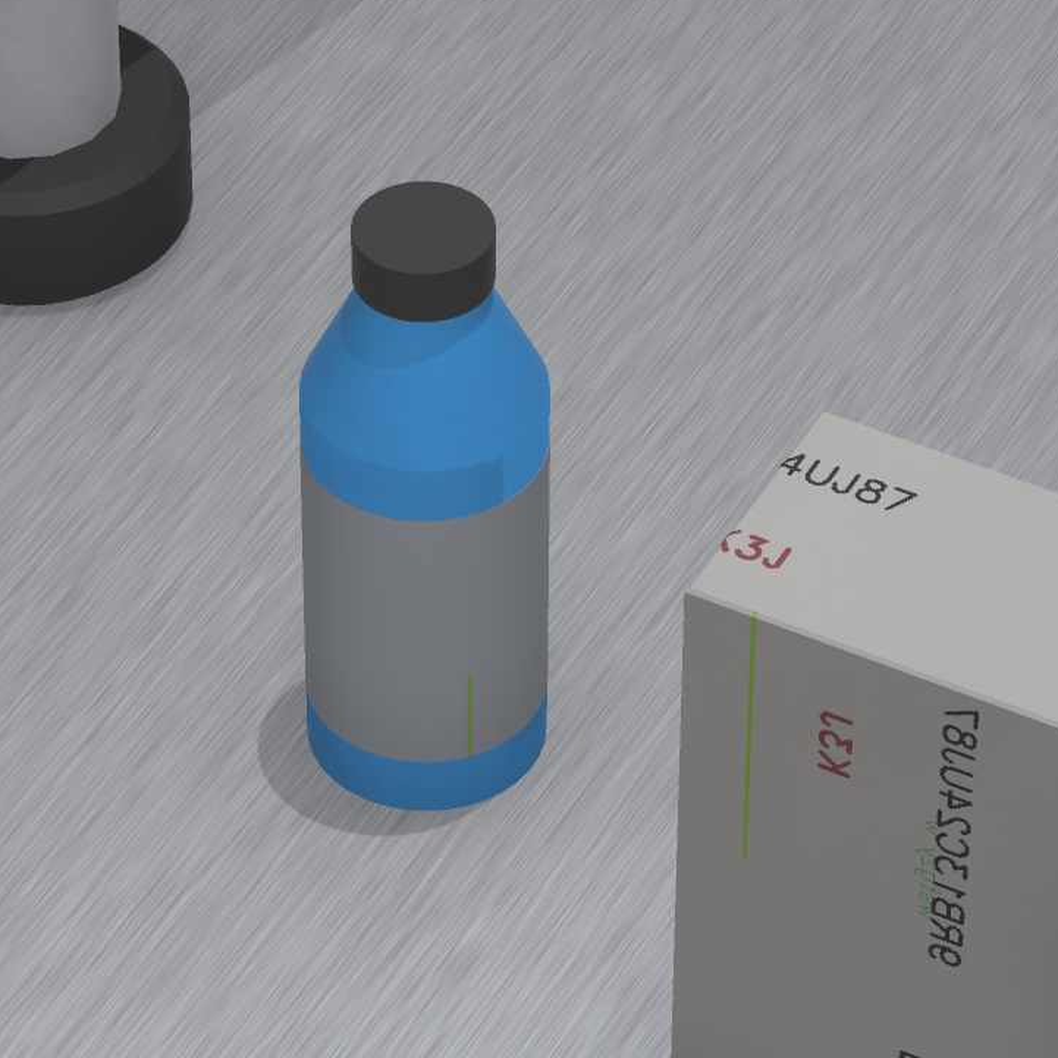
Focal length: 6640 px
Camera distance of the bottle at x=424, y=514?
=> Approx. 4.6 ft.
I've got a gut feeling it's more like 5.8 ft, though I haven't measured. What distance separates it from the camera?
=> Approx. 4.6 ft.
